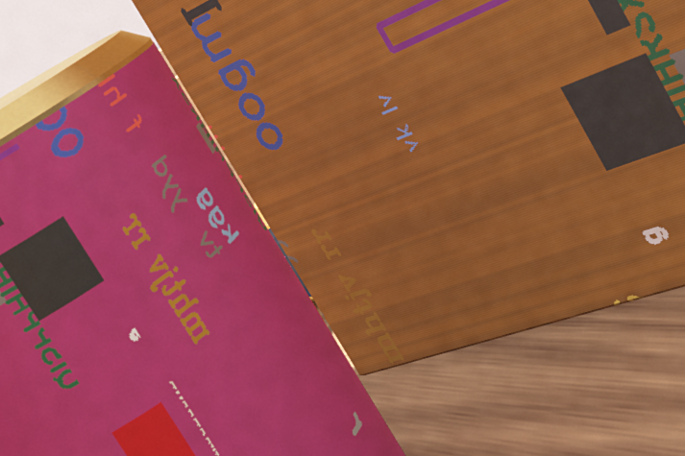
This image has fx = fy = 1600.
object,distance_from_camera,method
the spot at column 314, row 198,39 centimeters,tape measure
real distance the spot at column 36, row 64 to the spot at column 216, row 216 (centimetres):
310.1
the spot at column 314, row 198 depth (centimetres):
39
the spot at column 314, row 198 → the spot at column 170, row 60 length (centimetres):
4.9
